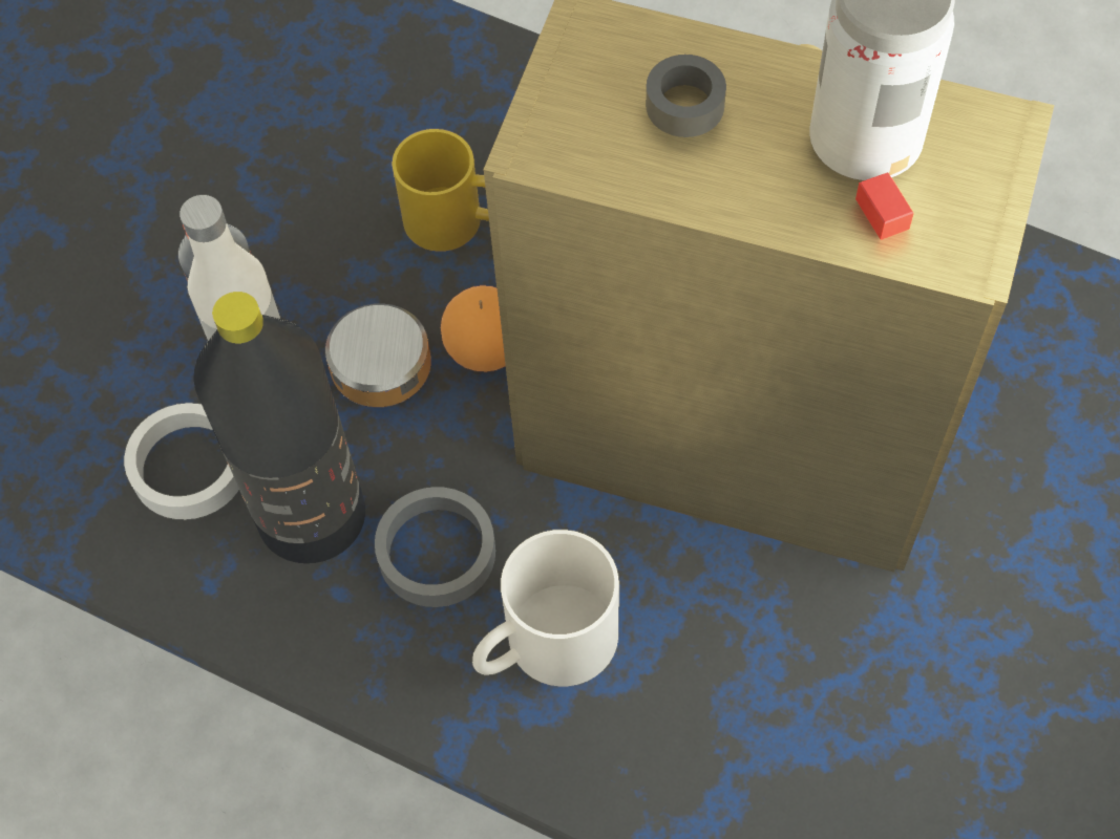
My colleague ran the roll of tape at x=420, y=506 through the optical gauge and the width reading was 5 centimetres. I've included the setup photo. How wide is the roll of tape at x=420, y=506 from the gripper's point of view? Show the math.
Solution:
Real size ≈ 5.0 cm, as given
Answer: 5.0 cm
